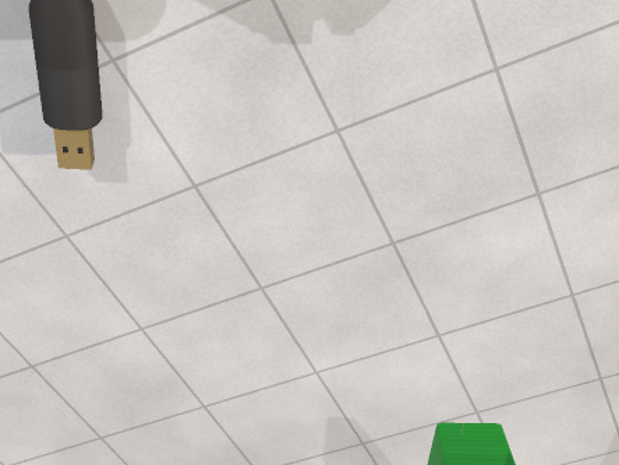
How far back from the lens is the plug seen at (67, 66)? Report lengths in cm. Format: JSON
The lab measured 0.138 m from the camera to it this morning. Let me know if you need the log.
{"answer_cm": 13.8}
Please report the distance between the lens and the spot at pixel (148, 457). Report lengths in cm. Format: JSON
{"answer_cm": 22.3}
